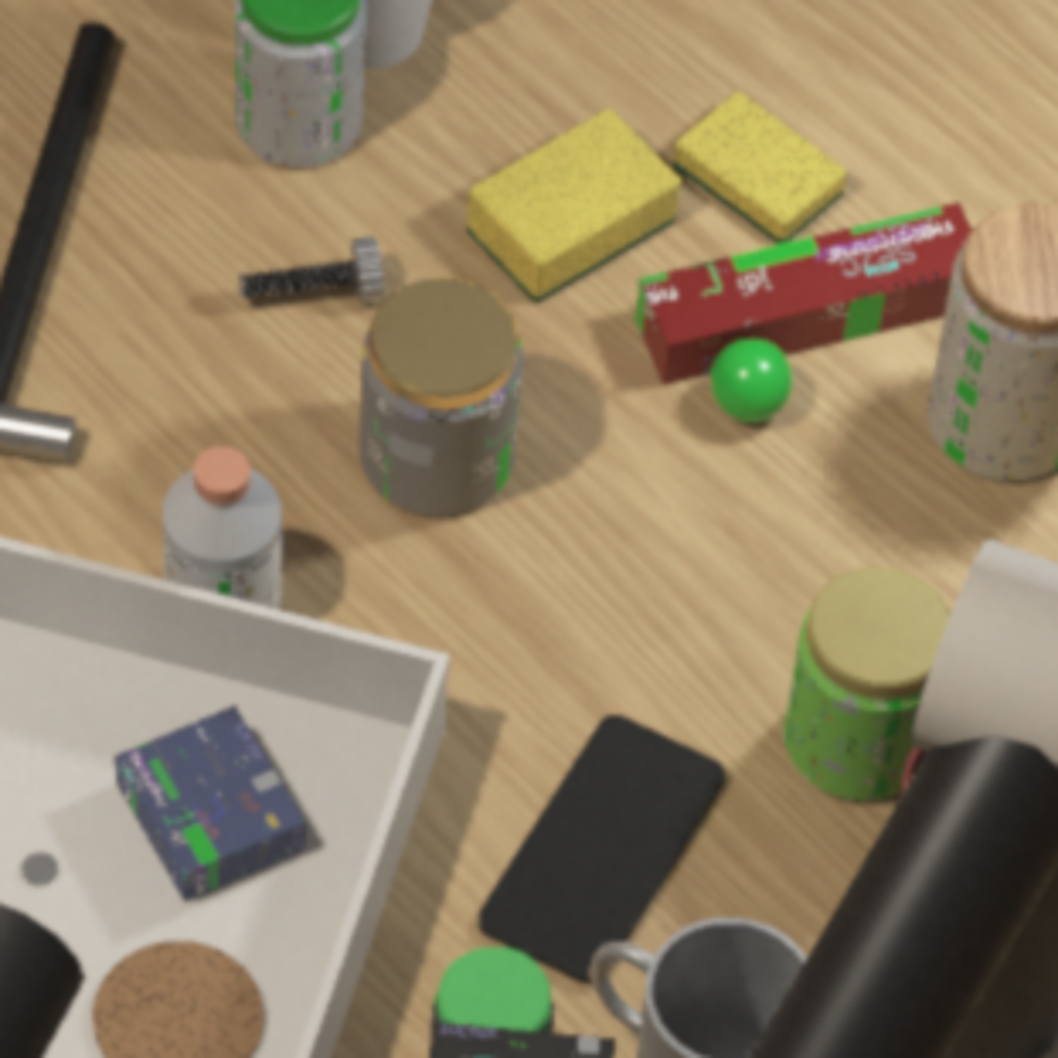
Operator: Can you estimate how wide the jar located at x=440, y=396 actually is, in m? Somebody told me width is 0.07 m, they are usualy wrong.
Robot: 0.09 m
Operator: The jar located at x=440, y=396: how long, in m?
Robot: 0.13 m
